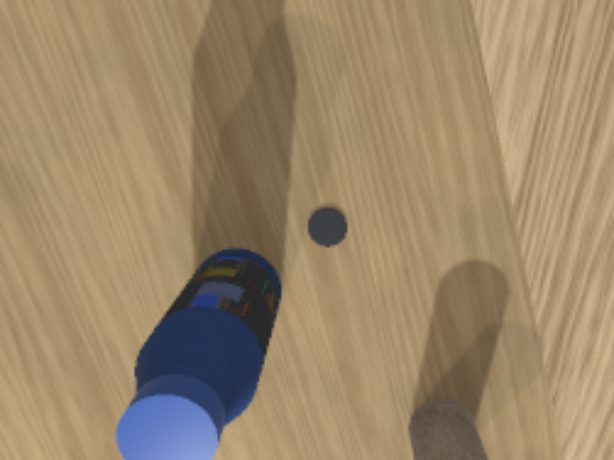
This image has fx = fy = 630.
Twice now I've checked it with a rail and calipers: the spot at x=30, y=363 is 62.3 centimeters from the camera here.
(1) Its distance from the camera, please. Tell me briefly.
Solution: The camera is separated from the spot at x=30, y=363 by 62.3 centimeters.
